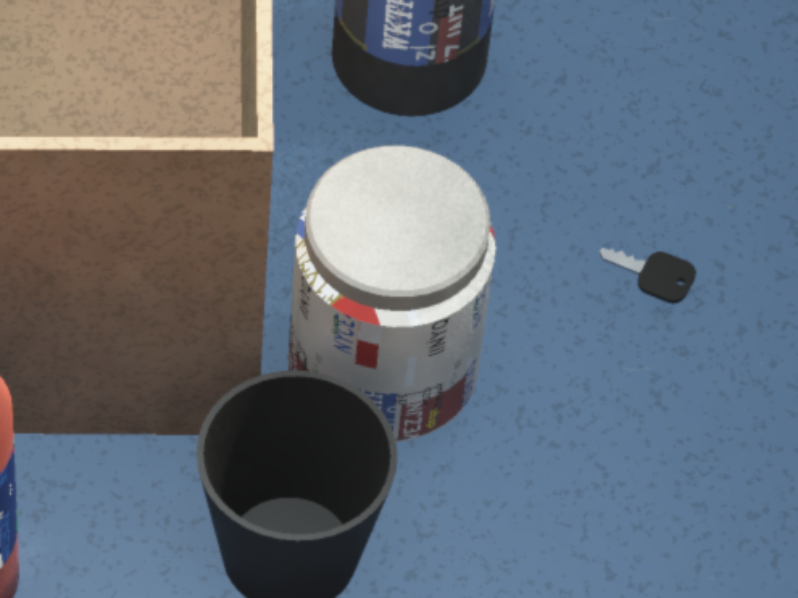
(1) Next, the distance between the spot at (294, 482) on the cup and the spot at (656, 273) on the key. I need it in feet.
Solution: 0.7 ft
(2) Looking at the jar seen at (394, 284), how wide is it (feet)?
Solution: 0.3 ft
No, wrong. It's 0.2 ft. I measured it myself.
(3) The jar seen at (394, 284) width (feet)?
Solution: 0.2 ft
